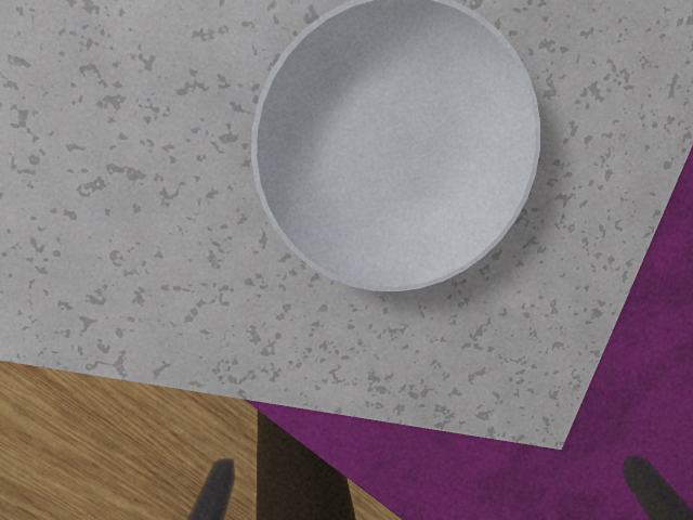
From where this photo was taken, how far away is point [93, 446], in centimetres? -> approximately 105 cm
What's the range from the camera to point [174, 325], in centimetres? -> approximately 35.4 cm
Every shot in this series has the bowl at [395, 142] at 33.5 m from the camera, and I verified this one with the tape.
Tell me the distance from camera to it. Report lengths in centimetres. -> I think there's been a mix-up: it looks like 33.5 cm, not 33.5 m.
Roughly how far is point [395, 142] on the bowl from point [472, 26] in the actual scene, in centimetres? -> approximately 7.6 cm
